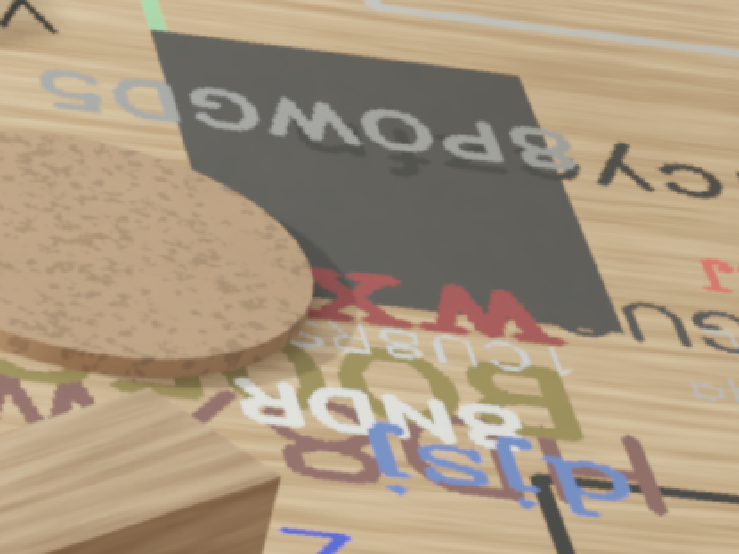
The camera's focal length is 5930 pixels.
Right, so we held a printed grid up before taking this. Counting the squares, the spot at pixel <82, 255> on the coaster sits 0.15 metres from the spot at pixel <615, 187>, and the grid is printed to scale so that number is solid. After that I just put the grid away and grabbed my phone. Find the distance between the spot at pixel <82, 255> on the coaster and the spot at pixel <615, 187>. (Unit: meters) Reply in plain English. The Euclidean distance from the spot at pixel <82, 255> on the coaster to the spot at pixel <615, 187> measures 0.15 metres.
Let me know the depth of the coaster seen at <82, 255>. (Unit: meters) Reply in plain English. Relative to the camera, the coaster seen at <82, 255> sits at a depth of 1.23 metres.
